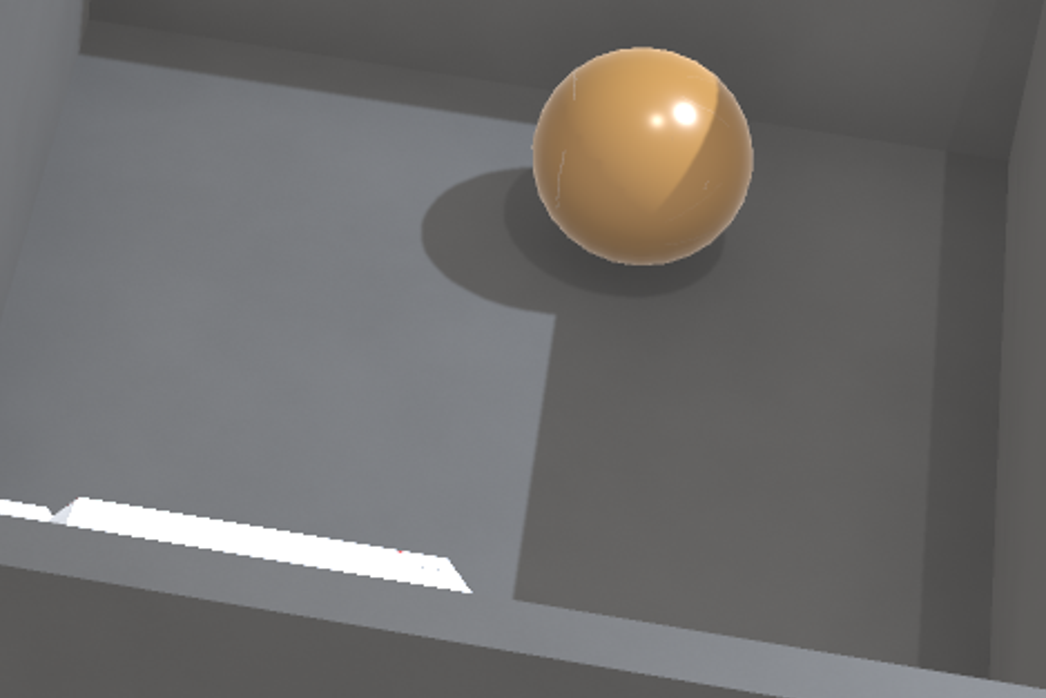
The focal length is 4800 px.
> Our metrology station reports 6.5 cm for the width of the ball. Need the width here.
6.5 cm
